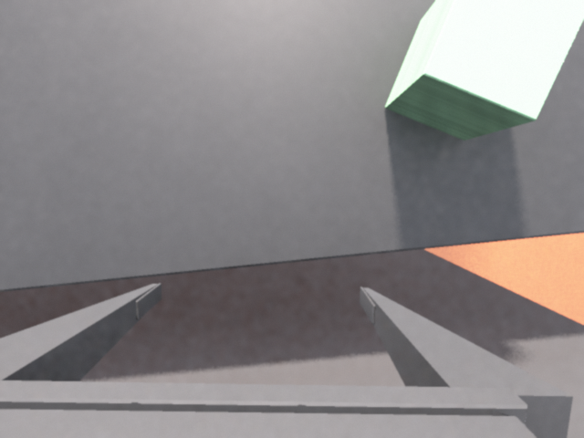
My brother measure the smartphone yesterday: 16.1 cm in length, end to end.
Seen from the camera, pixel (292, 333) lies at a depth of 27 cm.
